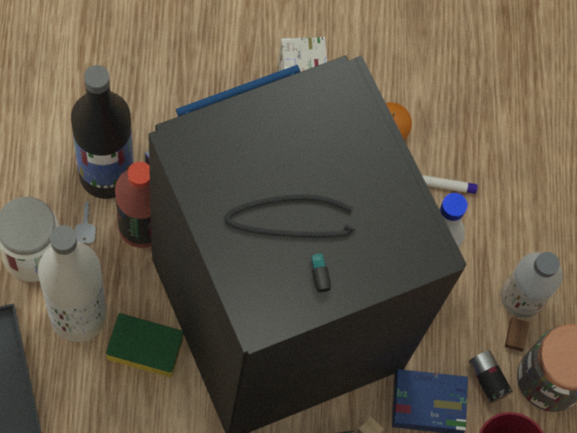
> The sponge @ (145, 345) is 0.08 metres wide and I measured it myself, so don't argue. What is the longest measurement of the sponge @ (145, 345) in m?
approximately 0.12 metres
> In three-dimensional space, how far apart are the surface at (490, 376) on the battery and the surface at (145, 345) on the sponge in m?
approximately 0.57 metres
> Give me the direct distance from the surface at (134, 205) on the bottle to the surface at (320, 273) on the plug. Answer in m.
approximately 0.51 metres
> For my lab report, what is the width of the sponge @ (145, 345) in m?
0.08 metres
